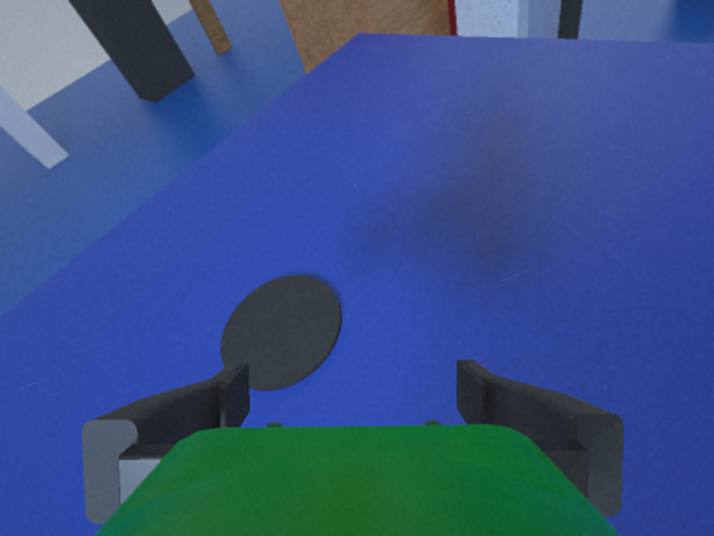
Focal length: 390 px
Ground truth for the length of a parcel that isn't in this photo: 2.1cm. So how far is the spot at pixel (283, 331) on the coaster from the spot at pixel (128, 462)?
About 19.2cm
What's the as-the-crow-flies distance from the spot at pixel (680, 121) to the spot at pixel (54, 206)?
About 263.4cm
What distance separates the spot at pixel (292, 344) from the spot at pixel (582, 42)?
About 42cm
